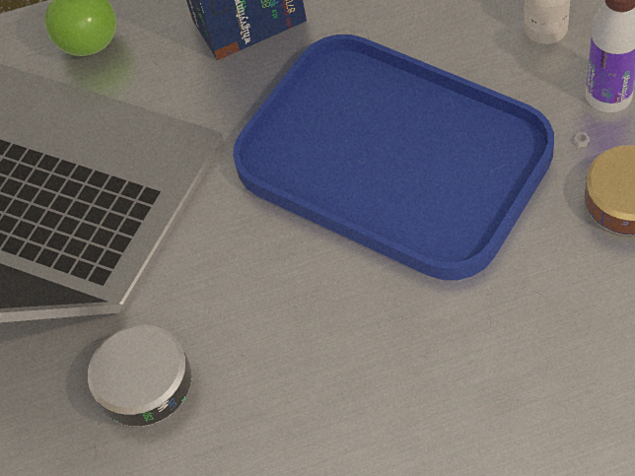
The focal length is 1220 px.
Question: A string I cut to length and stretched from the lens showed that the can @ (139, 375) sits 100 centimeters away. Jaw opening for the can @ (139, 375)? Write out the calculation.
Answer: Depth ≈ 100.0 cm (as stated)
Edges: (95, 397), (184, 353)
Size in the image = √((184 − 95)² + (397 − 353)²) = 99 px
True size = depth × size in the image / focal length = 100.0 × 99 / 1220 = 8.1 cm
